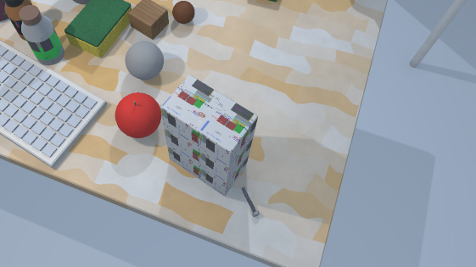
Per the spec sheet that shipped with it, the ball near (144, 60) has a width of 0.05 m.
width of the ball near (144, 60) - 0.05 m
